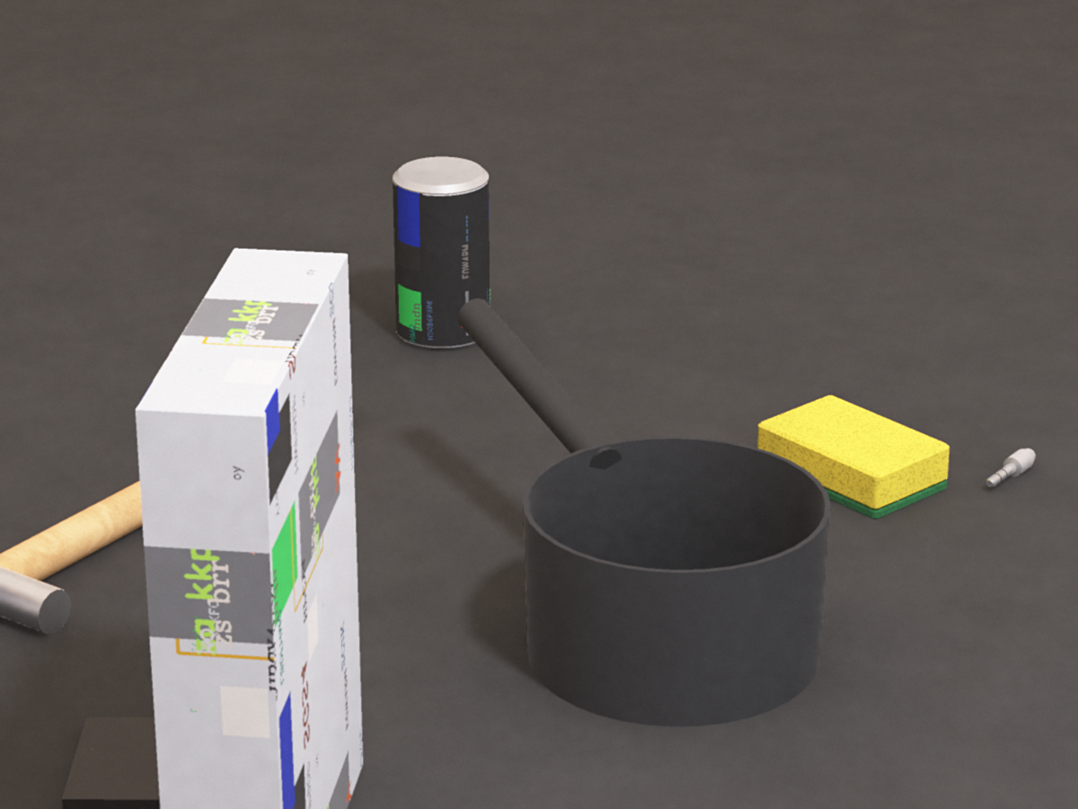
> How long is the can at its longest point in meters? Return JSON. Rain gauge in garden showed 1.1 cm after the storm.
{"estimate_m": 0.13}
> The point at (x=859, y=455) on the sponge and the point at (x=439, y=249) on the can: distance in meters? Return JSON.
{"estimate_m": 0.36}
